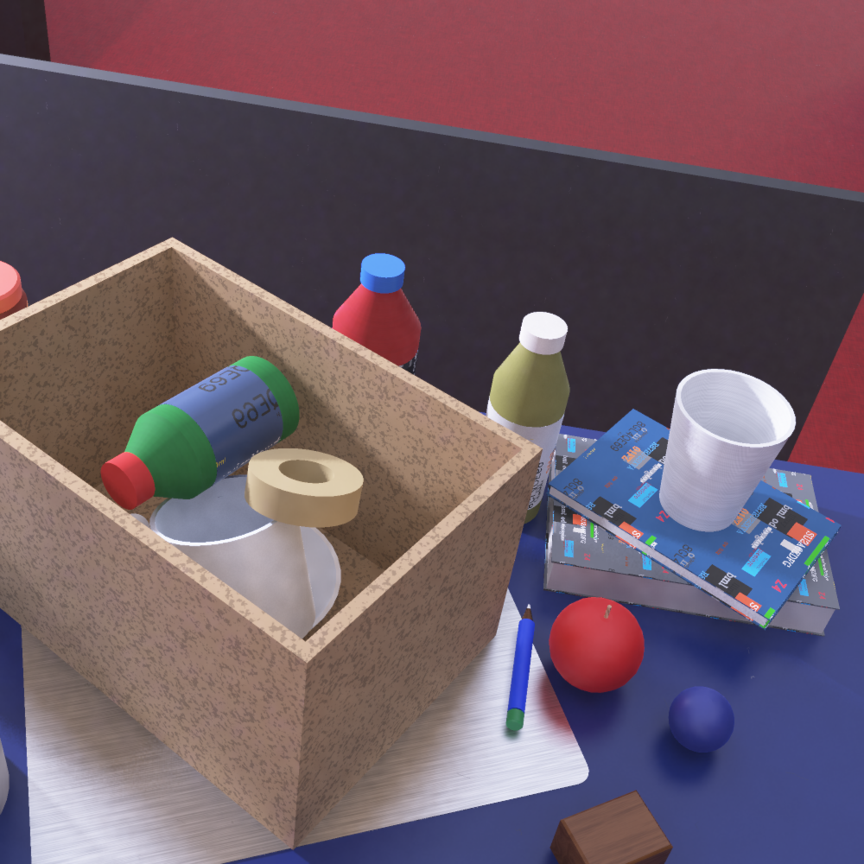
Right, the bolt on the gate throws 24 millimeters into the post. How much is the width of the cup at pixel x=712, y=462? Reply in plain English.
About 71 millimeters.
